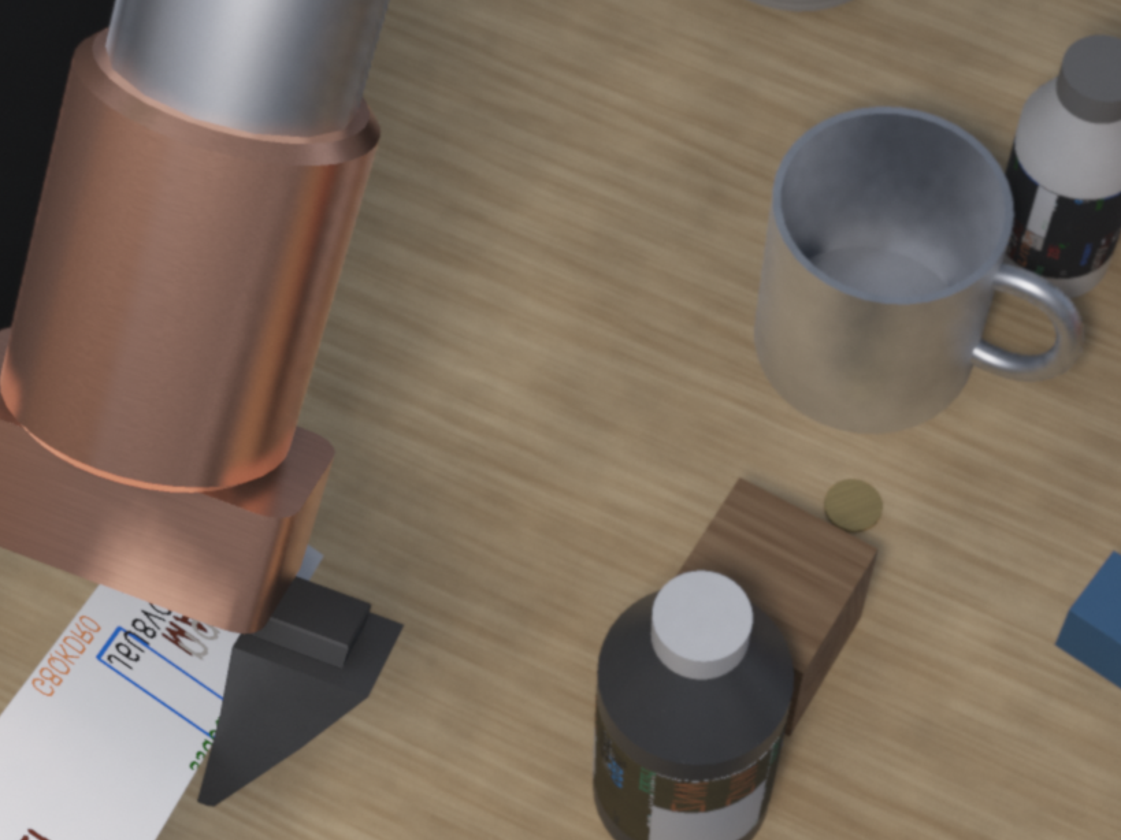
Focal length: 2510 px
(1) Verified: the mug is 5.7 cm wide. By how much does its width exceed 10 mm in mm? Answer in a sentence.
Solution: That would be 47 mm.
